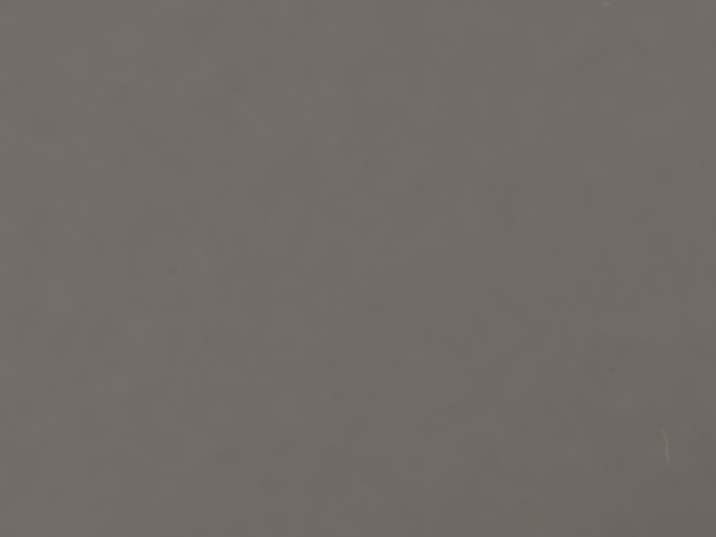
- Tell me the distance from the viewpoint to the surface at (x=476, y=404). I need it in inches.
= 15.3
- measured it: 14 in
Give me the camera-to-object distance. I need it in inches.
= 14
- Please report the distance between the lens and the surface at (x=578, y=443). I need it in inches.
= 14.9
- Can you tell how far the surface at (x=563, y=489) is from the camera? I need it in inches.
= 15
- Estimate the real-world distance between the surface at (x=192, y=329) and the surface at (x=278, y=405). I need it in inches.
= 0.9
